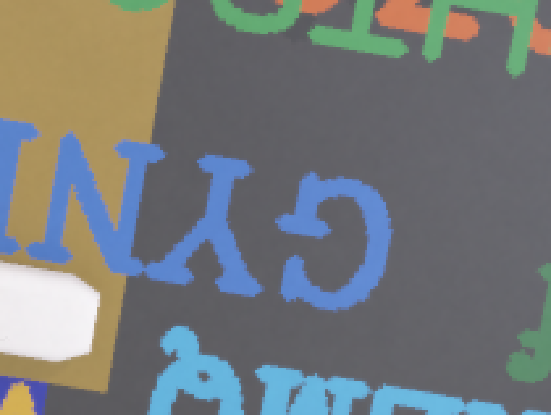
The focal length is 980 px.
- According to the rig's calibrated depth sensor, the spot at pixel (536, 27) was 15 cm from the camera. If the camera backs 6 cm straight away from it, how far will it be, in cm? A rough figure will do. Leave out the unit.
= 21
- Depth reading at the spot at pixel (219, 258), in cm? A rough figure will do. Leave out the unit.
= 15
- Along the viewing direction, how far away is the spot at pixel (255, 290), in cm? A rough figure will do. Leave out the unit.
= 15
